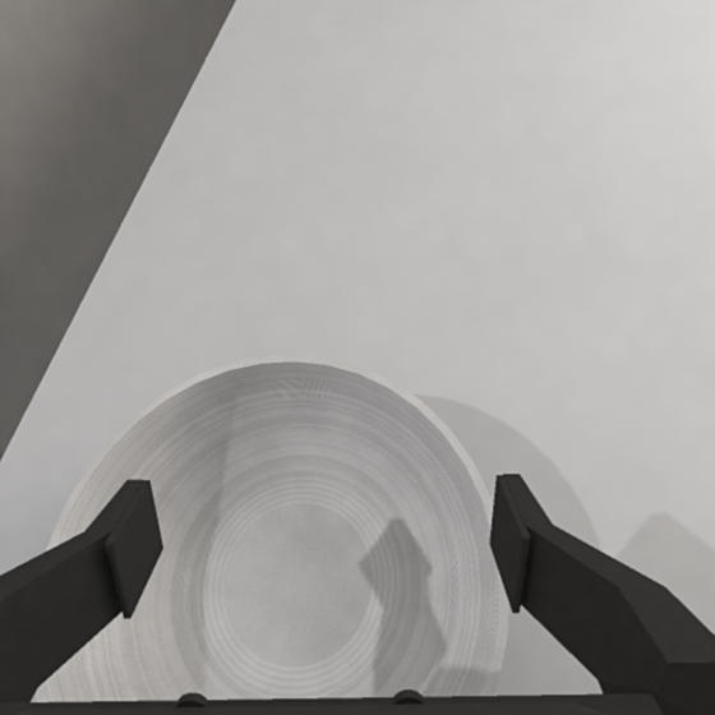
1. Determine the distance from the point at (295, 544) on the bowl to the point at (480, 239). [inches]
Around 7 in.
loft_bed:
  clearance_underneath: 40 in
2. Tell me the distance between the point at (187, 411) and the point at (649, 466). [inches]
Around 7.4 in.
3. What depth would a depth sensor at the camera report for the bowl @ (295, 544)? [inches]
Around 8.5 in.
